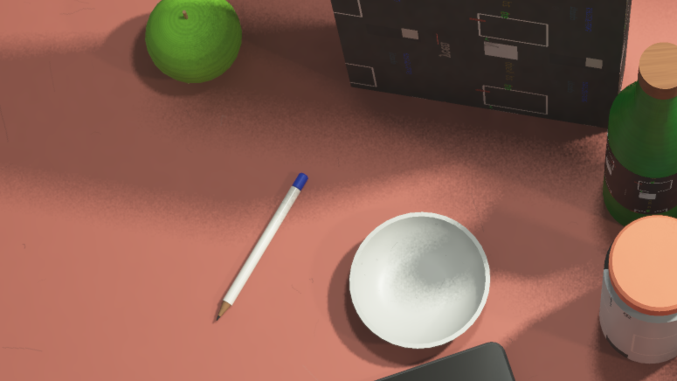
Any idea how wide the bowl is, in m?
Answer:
0.09
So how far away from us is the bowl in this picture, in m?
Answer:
1.36
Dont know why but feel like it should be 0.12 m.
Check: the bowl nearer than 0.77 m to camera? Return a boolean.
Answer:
False
